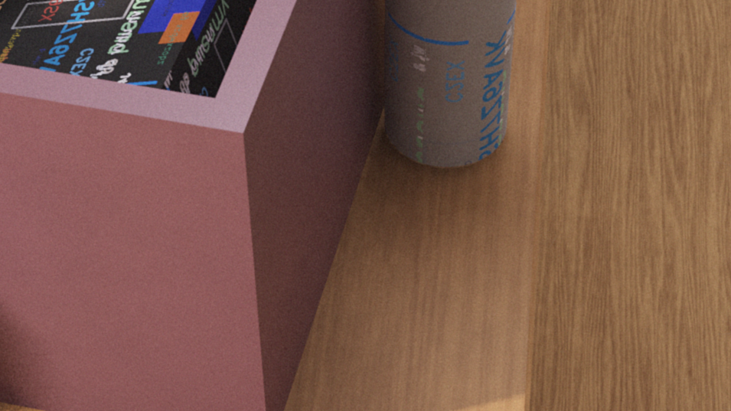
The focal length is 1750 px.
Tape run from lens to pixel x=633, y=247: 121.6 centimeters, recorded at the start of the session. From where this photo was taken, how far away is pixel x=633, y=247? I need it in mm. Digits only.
1216
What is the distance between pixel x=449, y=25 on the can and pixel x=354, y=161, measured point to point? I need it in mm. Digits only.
55
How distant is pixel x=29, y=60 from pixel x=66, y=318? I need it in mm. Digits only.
72
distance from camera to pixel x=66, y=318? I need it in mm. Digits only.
442
